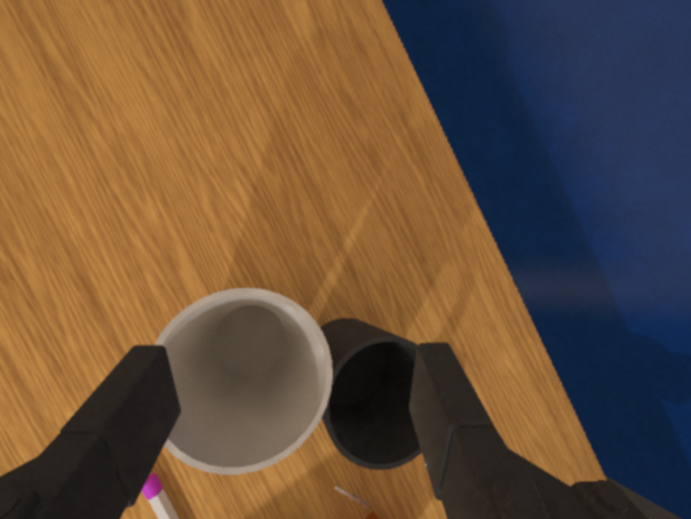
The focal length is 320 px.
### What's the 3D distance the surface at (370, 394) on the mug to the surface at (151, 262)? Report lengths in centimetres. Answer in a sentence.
I get 19.8 centimetres.

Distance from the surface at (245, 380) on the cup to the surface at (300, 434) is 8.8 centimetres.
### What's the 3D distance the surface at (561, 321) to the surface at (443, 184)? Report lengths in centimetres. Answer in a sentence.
I get 51.5 centimetres.

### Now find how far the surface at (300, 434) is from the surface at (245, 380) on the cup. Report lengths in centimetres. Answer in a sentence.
I get 8.8 centimetres.

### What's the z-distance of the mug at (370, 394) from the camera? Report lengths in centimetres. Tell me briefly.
Depth: 24.6 centimetres.

